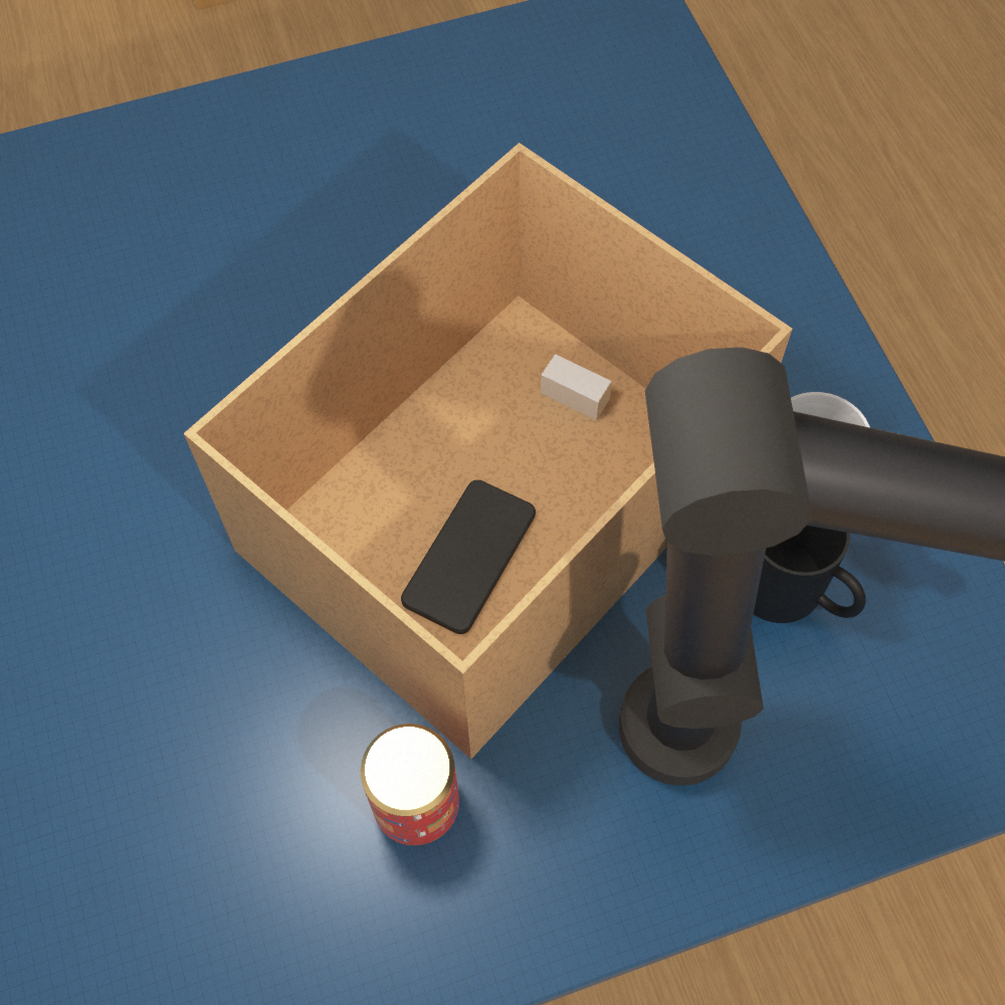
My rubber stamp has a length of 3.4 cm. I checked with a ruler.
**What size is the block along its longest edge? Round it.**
My estimate is 7 cm.

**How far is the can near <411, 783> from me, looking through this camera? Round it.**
It's about 103 cm away.

